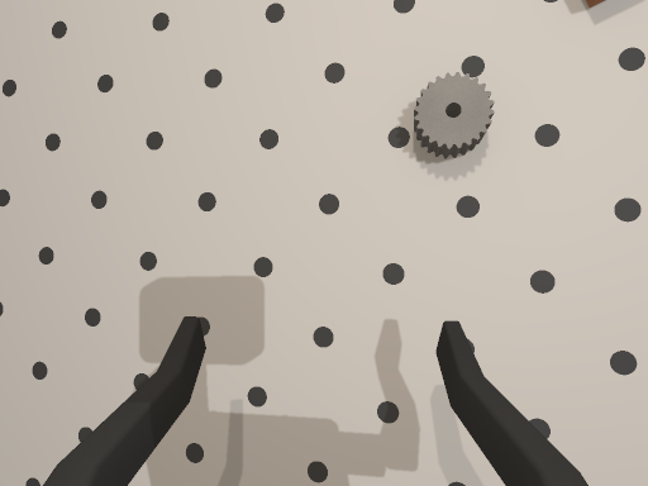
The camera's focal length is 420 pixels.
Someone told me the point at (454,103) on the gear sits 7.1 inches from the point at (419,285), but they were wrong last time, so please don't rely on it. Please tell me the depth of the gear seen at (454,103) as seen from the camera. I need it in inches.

7.2 inches

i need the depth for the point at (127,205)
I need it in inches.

9.3 inches

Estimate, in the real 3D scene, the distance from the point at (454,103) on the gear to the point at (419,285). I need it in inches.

3.3 inches

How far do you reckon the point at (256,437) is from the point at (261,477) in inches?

0.8 inches

